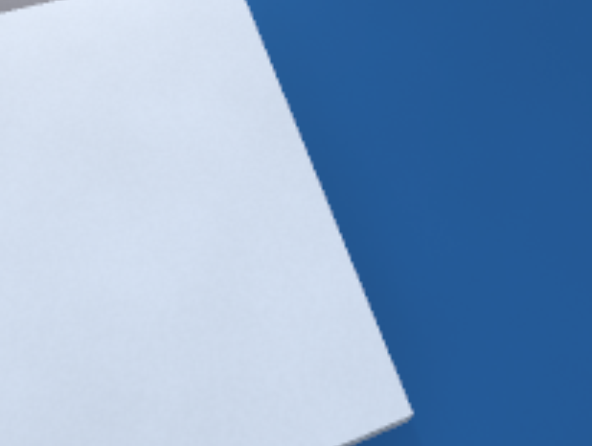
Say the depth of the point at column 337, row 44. 15.7 cm
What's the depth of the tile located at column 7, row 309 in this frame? 13.1 cm
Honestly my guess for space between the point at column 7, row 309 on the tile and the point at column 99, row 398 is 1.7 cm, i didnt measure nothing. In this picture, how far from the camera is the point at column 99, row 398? 12.7 cm
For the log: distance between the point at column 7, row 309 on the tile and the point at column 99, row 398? 1.8 cm
